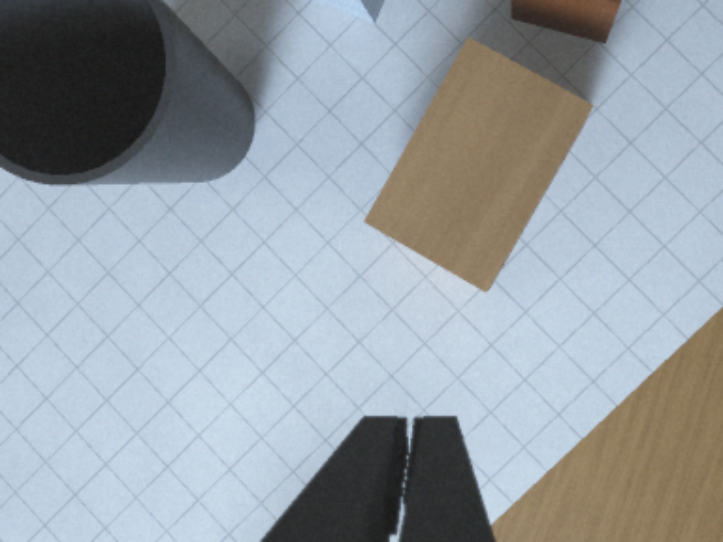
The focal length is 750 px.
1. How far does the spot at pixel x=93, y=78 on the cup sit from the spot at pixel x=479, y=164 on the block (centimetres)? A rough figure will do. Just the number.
14
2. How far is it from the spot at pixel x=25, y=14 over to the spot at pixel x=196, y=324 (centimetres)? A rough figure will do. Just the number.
13
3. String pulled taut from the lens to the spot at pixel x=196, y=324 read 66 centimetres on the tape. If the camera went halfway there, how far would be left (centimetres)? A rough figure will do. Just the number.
33
